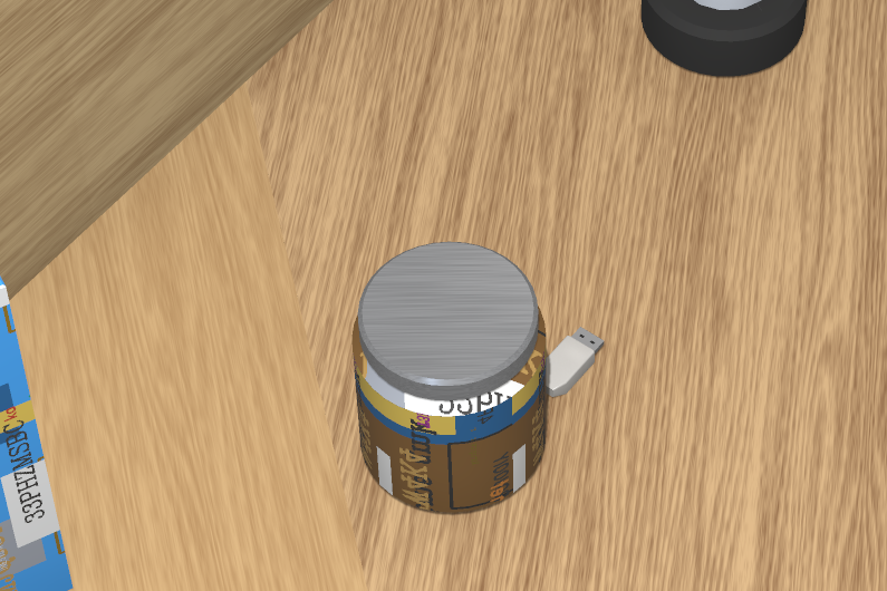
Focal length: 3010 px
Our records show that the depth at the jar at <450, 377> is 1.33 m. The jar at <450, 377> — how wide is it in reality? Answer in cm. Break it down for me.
Depth = 133.0 cm (your figure)
Edges: (355, 377), (546, 377)
Apparent size = 546 - 355 = 191 px
Actual size = depth * apparent size / focal length = 133.0 * 191 / 3010 = 8.4 cm
